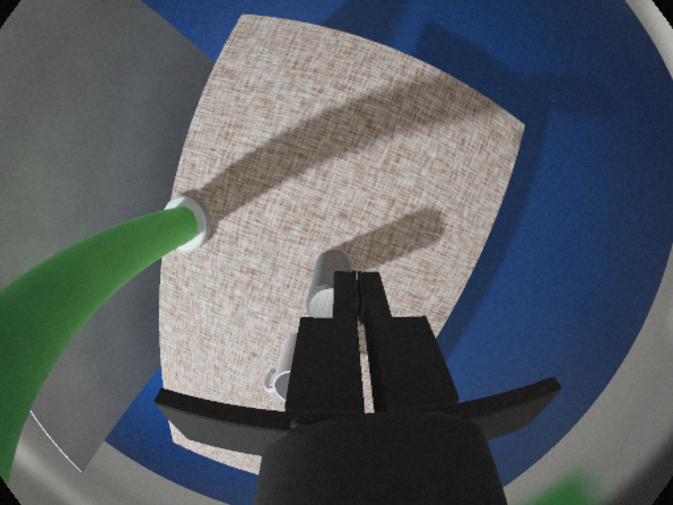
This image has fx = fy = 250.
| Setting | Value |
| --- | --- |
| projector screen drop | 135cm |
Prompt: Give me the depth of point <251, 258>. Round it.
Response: About 38cm.

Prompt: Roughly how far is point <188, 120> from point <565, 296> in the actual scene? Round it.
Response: About 228cm.

